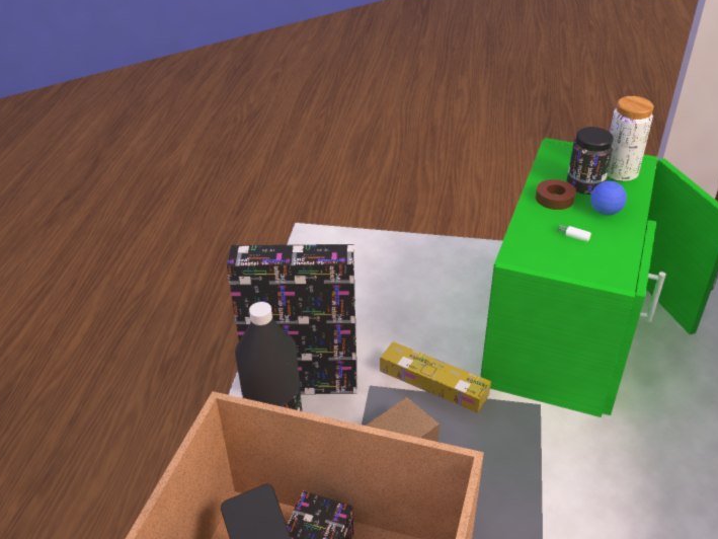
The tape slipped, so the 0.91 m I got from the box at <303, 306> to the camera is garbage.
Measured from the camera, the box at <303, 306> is 1.24 m away.
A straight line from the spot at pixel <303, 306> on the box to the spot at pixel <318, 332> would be 0.06 m long.
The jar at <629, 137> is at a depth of 1.32 m.
